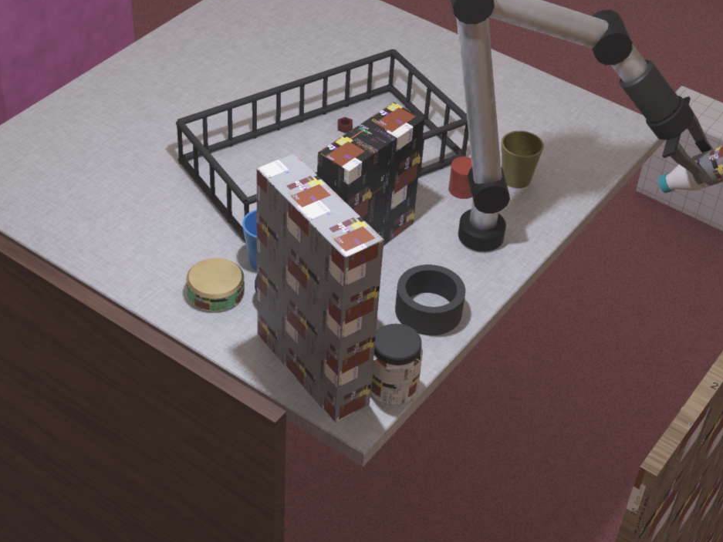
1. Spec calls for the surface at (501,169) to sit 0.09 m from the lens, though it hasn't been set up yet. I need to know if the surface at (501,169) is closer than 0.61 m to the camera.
no
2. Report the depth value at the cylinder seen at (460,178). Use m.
roughly 2.05 m
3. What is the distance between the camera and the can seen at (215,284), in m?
roughly 1.86 m
